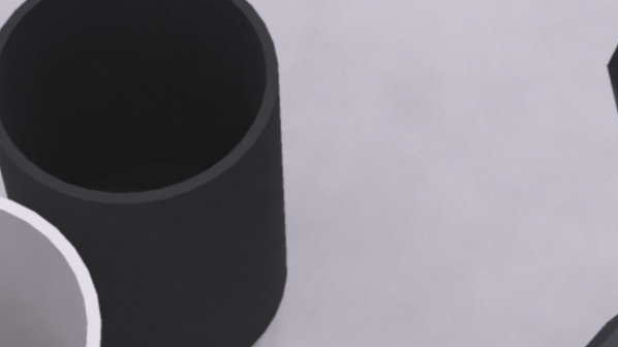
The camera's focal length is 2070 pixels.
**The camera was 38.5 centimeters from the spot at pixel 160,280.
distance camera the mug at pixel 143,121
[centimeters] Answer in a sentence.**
The camera sees the mug at pixel 143,121 at a depth of 43.2 centimeters.

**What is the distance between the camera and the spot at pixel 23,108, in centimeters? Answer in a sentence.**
In camera coordinates, the spot at pixel 23,108 has a depth of 40 centimeters.

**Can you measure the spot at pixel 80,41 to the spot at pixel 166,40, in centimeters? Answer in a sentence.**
Measured point to point, the spot at pixel 80,41 and the spot at pixel 166,40 are 1.7 centimeters apart.

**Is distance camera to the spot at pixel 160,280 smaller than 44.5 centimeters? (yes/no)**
yes

